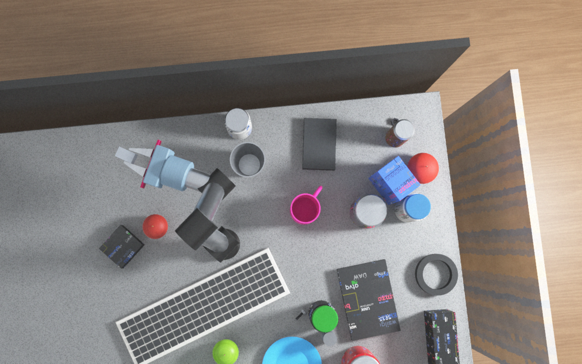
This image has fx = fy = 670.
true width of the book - 0.13 m
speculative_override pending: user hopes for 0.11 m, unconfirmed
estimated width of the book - 0.13 m
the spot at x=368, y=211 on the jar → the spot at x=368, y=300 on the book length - 0.24 m
